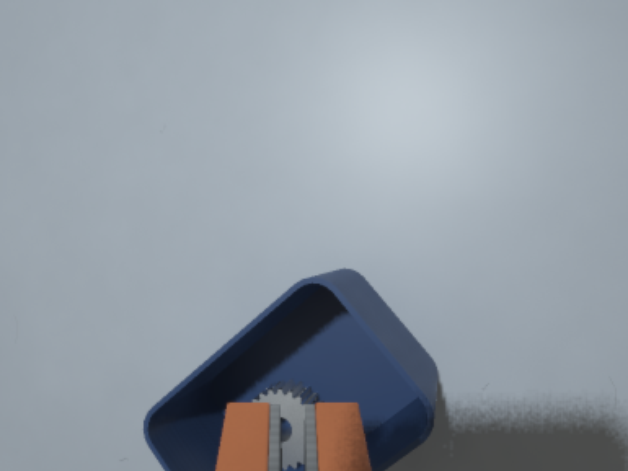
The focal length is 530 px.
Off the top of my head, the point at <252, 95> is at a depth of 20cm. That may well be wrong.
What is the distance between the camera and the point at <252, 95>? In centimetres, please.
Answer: 27.1cm
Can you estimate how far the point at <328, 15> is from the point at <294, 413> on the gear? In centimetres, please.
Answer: 19cm
